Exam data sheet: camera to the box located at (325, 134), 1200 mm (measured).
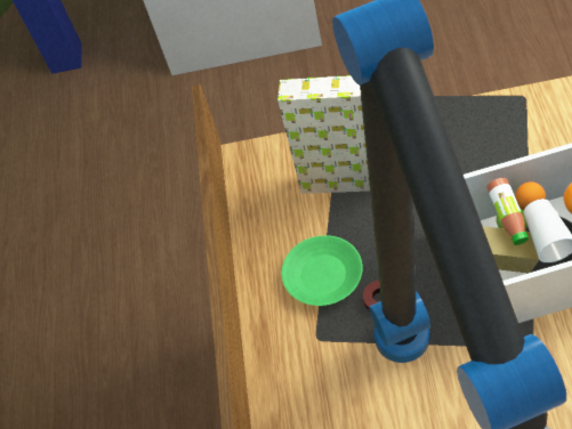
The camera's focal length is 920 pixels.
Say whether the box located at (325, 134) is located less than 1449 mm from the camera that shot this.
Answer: yes
